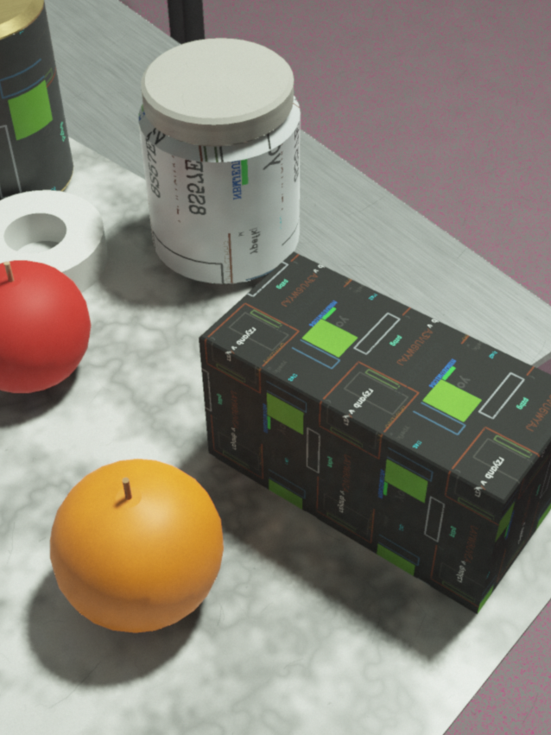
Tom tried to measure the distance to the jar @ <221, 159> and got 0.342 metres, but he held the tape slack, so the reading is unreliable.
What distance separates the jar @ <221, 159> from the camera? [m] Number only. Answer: 0.494
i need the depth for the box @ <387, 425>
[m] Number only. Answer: 0.395
